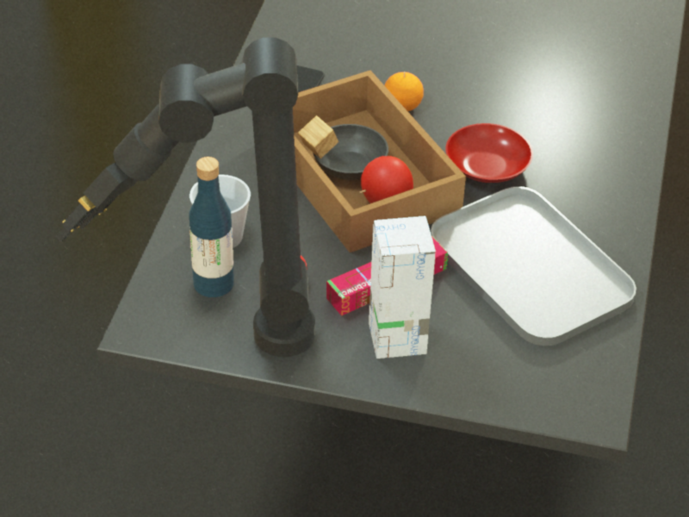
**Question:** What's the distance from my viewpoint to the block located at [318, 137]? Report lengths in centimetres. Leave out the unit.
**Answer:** 241

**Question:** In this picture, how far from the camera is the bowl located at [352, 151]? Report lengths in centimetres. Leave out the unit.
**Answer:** 250

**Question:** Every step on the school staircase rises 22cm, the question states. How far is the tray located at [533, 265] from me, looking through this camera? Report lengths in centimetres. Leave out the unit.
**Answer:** 232

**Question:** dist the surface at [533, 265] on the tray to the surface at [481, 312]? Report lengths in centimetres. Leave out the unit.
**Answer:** 13

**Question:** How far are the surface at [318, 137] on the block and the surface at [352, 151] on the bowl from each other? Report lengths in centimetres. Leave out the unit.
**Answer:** 11

